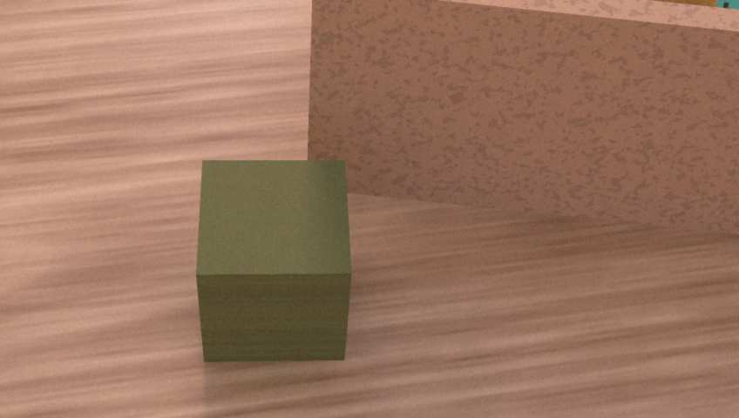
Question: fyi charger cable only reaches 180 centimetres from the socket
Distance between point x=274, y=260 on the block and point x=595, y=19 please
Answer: 9.9 centimetres

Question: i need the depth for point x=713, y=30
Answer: 27.7 centimetres

